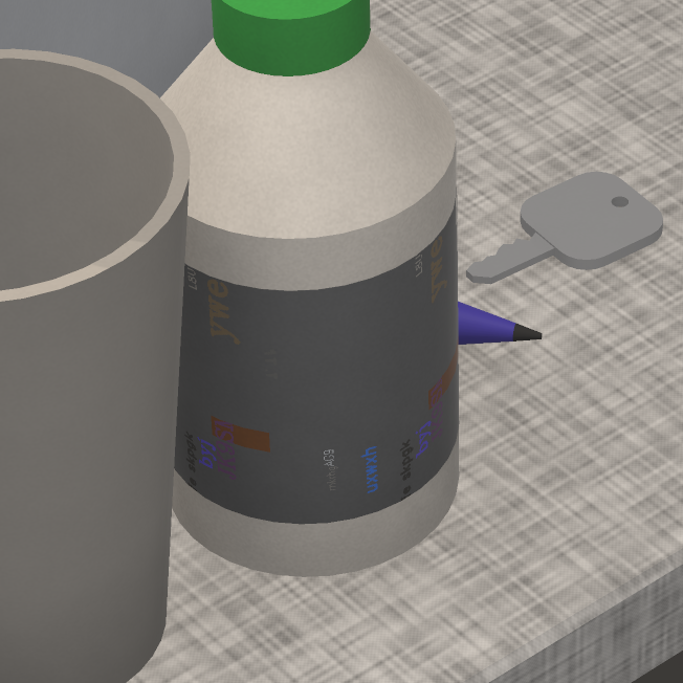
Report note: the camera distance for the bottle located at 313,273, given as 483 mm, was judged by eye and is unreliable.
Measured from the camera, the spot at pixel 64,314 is 618 mm away.
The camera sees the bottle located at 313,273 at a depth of 669 mm.
